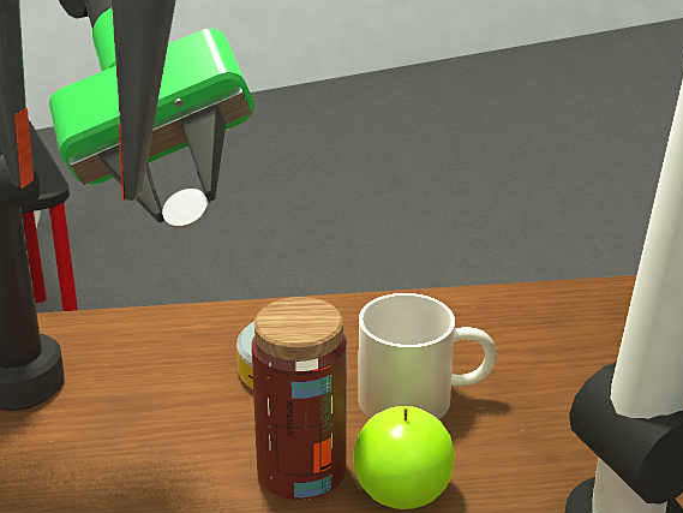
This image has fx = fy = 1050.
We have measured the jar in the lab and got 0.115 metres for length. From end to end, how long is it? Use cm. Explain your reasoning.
Actual size ~ 11.5 cm (as stated)
No estimate is needed, so the answer is 11.5 cm.
